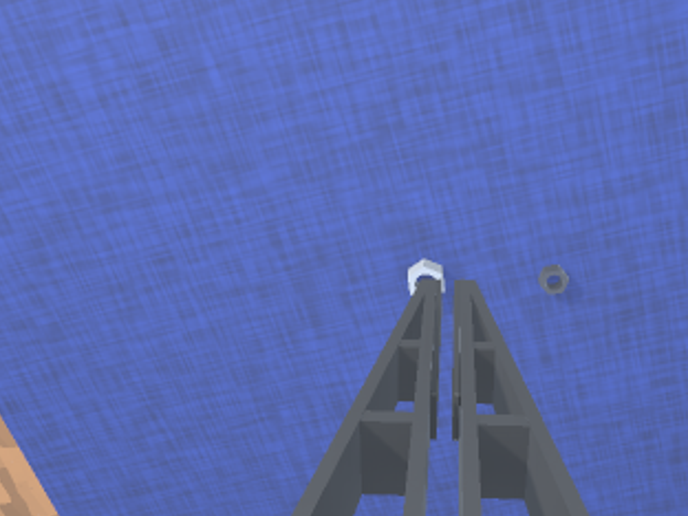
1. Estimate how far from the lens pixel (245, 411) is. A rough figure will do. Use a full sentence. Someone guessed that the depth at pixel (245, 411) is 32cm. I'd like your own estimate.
The camera is separated from pixel (245, 411) by 29cm.
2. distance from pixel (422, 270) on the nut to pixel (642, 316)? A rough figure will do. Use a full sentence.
A straight line from pixel (422, 270) on the nut to pixel (642, 316) would be 9cm long.
